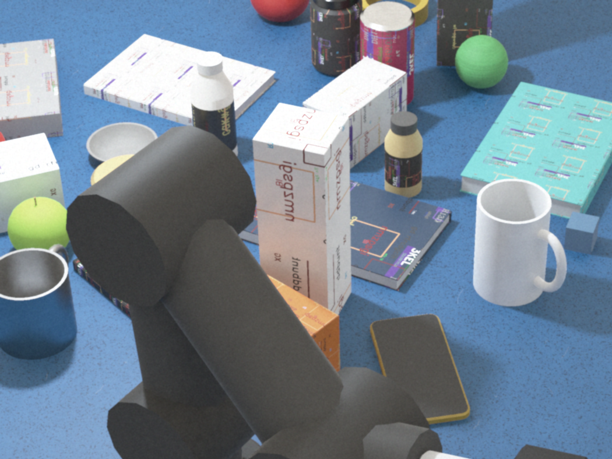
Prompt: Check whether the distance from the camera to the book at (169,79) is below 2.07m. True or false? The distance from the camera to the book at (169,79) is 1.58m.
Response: True

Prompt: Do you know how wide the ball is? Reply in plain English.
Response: 0.05m wide.

